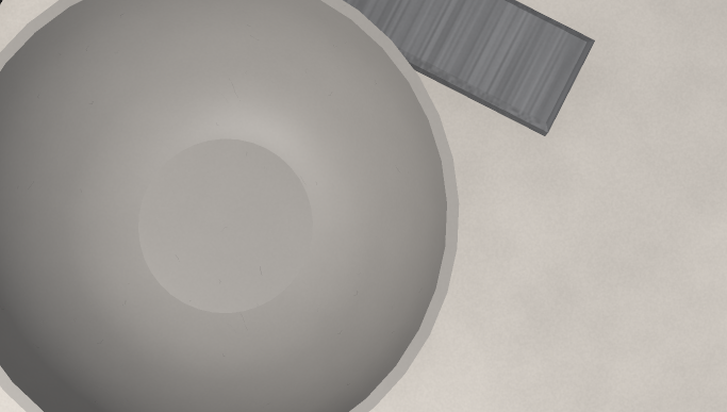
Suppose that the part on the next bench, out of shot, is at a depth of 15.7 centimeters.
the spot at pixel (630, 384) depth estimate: 35.5 centimeters
